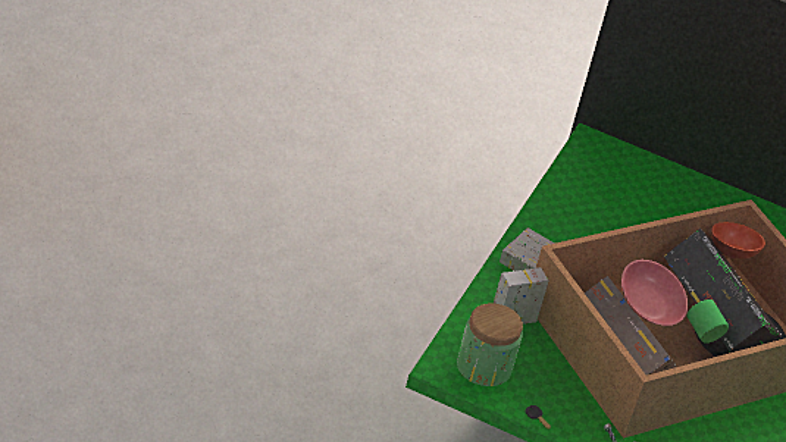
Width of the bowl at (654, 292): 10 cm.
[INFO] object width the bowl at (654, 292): 10 cm.
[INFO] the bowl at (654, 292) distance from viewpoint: 250 cm.
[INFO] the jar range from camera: 238 cm.
